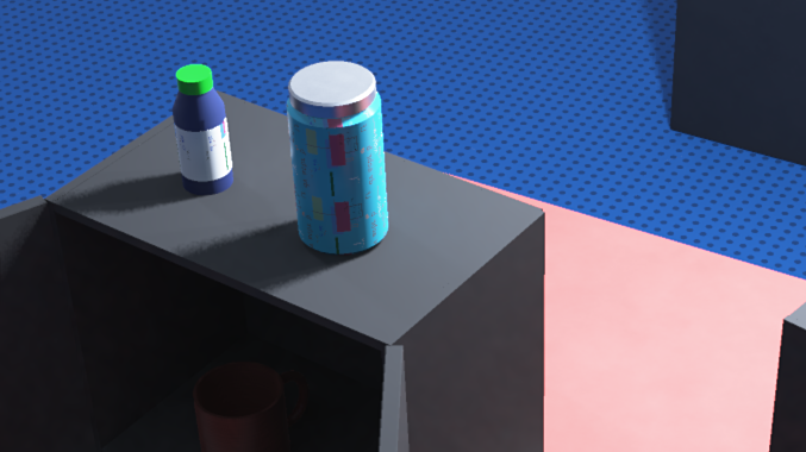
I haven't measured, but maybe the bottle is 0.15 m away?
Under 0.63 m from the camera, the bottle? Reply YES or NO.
NO

